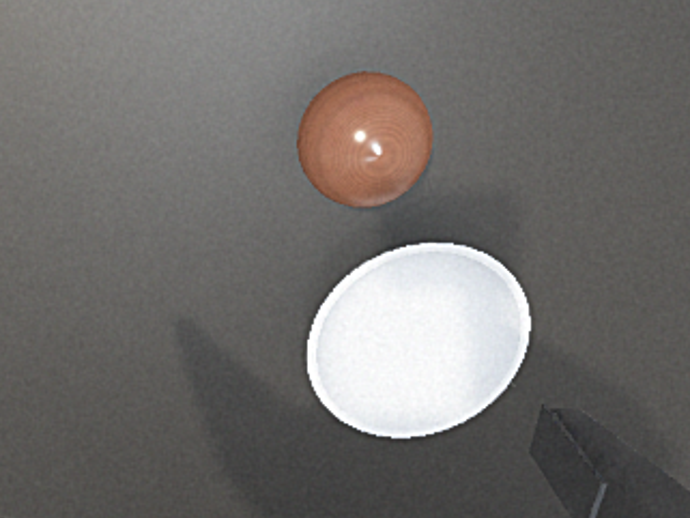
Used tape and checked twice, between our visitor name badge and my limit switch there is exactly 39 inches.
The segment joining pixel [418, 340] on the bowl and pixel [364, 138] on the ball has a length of 3.9 inches.
